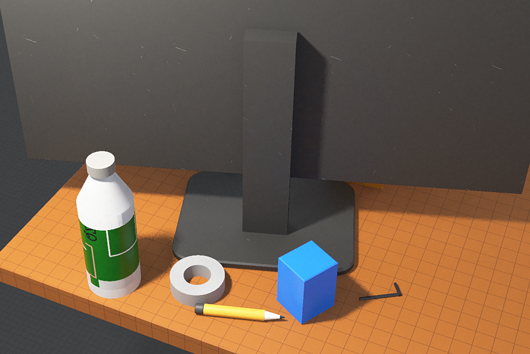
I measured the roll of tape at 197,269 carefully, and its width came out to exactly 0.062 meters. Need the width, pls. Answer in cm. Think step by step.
Physical span ~ 6.2 cm (from the question)
Answer: 6.2 cm
